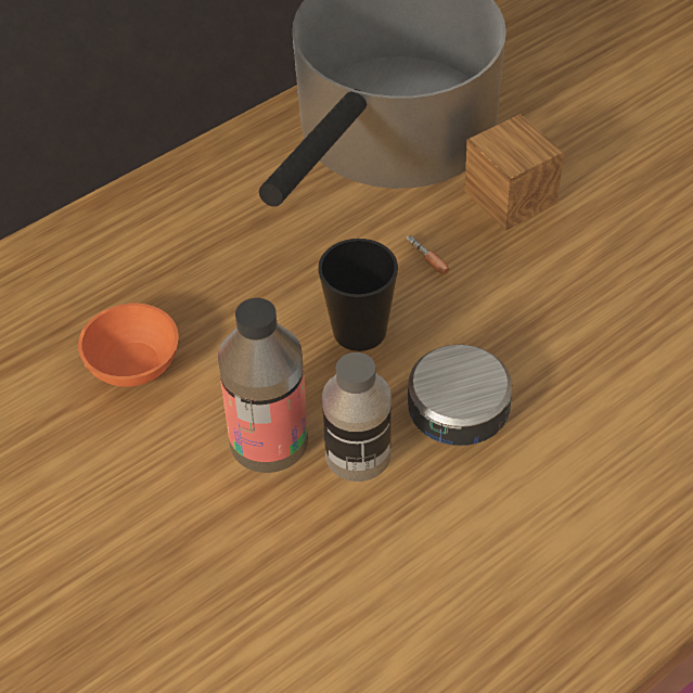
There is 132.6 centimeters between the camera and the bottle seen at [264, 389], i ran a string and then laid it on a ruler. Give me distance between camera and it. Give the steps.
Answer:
Depth = 132.6 cm (your figure)
No estimate is needed, so the answer is 132.6 cm.
